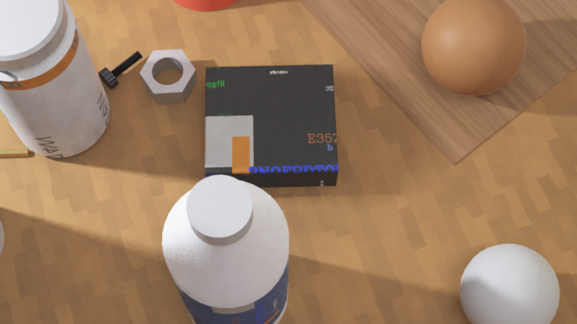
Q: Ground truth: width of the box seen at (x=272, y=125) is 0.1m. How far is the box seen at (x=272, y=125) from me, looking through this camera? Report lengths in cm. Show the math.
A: Physical span ≈ 10.0 cm (given)
Opposite edges: (205, 127), (335, 125)
Span in pixels = √((335 − 205)² + (127 − 125)²) = 130 px
Focal length ≈ 900 px
Distance = focal length × physical span / span in pixels = 900 × 10.0 / 130 = 69.2 cm
